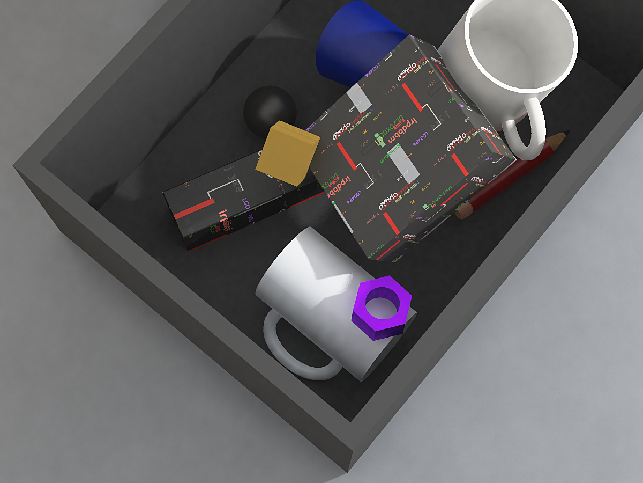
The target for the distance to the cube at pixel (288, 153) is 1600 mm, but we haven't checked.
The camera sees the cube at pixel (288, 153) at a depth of 938 mm.
